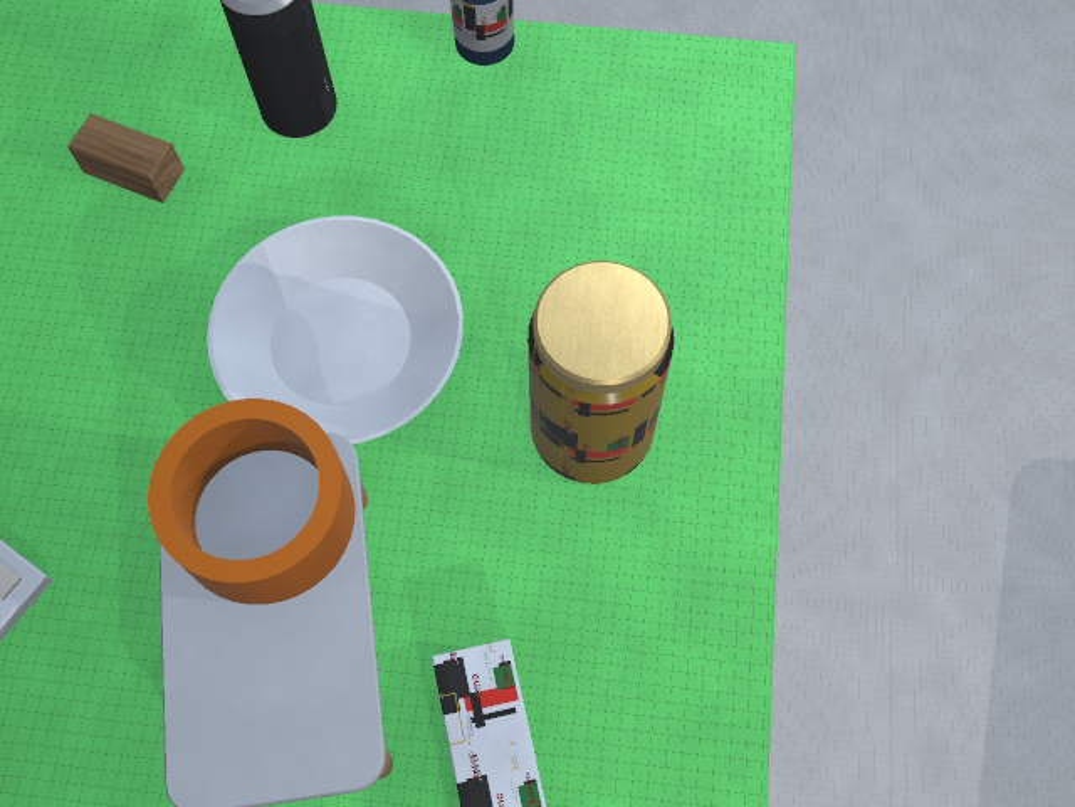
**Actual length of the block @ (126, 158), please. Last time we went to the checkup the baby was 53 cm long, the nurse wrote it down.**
About 6.9 cm.

